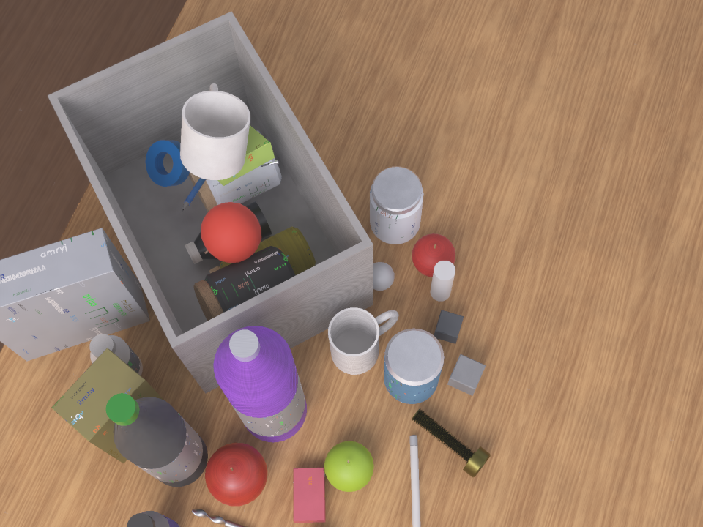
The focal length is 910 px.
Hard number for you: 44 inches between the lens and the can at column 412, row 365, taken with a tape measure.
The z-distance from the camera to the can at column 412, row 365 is 44 inches.
